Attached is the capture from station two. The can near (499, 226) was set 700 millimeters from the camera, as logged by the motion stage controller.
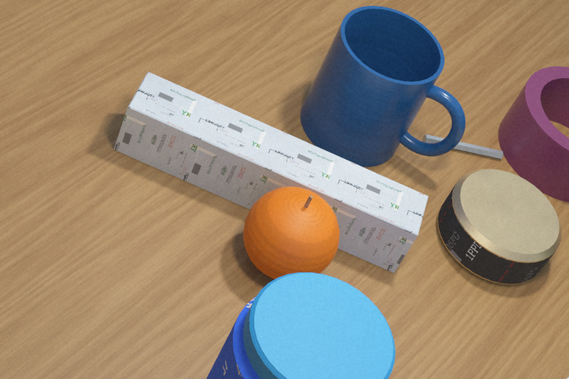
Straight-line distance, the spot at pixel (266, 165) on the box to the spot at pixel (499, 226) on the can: 137 millimeters.
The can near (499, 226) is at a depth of 700 millimeters.
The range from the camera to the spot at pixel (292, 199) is 638 millimeters.
